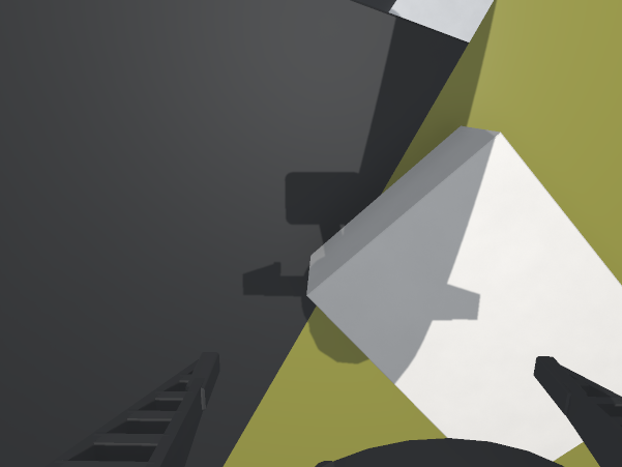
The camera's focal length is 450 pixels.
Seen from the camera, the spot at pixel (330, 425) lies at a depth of 45 cm.
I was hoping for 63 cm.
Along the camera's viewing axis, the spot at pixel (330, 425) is 45 cm out.
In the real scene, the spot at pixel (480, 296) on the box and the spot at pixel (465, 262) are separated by 3 cm, point to point.
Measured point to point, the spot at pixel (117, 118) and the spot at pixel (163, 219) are 9 cm apart.
